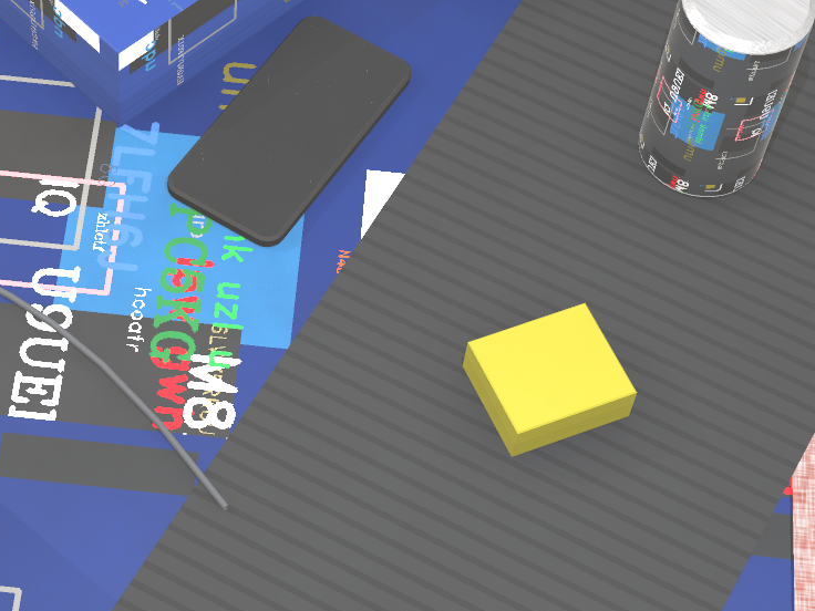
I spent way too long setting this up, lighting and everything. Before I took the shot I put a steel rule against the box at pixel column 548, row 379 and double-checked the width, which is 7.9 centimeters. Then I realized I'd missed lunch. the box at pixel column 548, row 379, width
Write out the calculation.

Actual size ≈ 7.9 cm (your figure)
No estimate is needed, so the answer is 7.9 cm.
